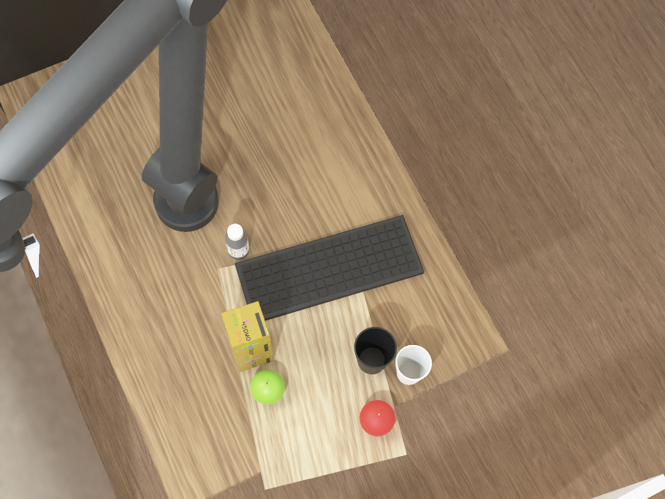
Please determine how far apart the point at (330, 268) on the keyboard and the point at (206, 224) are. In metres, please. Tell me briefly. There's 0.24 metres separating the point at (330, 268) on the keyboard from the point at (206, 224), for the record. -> From what you told me, 0.24 metres.
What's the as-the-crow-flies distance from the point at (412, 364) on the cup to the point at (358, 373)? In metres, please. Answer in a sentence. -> It comes to 0.1 metres.
